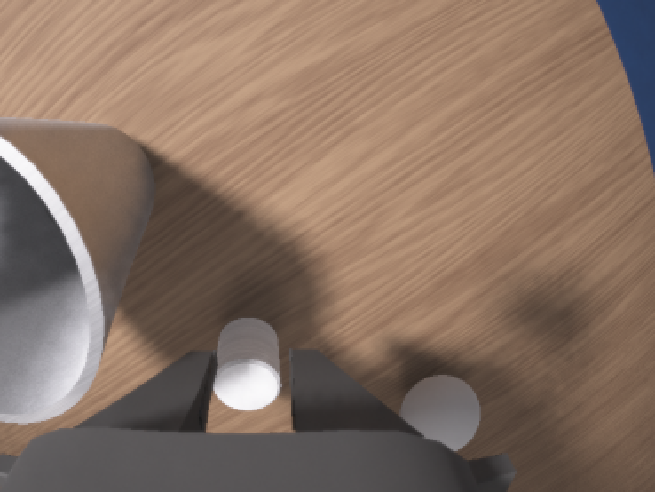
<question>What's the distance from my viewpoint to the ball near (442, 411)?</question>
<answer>The camera is 0.176 m from the ball near (442, 411).</answer>
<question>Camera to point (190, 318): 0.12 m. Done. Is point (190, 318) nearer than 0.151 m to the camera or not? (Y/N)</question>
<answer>Y</answer>
